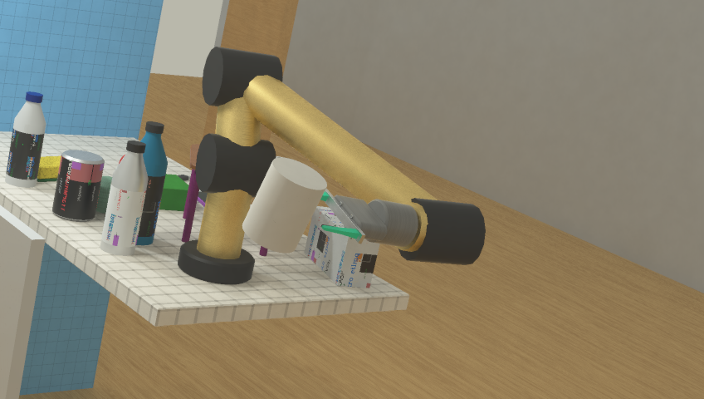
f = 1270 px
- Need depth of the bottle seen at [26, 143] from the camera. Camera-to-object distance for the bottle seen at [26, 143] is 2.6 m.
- 2.6 m
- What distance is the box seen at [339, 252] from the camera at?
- ~2.45 m
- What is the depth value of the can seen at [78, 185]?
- ~2.45 m
